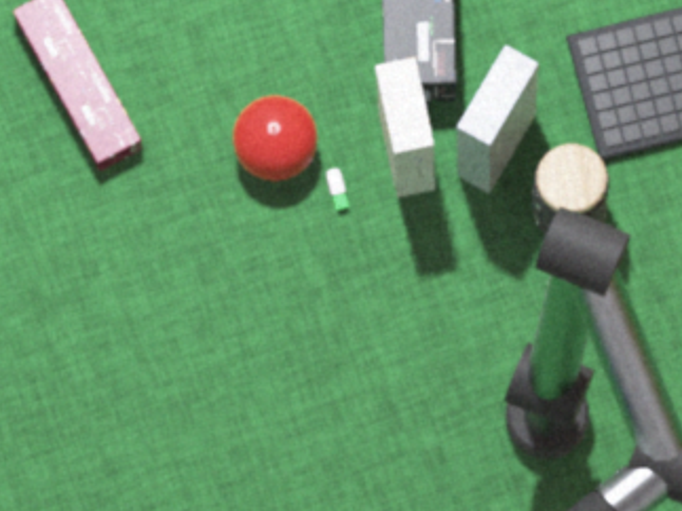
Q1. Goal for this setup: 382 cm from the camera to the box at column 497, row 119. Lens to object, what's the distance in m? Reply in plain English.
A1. Along the camera's viewing axis, the box at column 497, row 119 is 4.87m out.

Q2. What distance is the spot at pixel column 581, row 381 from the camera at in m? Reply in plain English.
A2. The spot at pixel column 581, row 381 is at a depth of 4.81m.

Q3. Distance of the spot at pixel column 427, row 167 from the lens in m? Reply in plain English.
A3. The camera is separated from the spot at pixel column 427, row 167 by 4.96m.

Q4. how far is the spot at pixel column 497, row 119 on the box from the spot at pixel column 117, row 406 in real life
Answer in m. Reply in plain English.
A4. A string stretched from the spot at pixel column 497, row 119 on the box to the spot at pixel column 117, row 406 would measure 0.47m.

